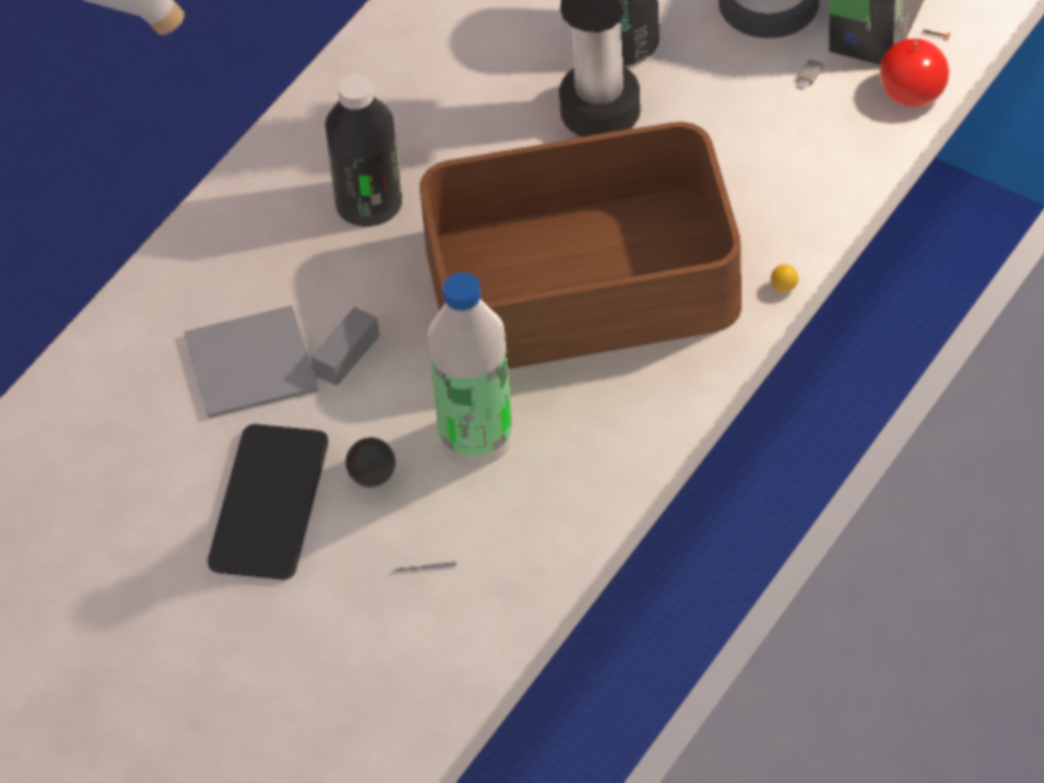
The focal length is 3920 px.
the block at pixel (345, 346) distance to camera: 3.39 meters.
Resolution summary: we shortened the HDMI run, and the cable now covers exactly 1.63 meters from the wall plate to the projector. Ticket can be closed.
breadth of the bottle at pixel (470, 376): 0.06 meters.
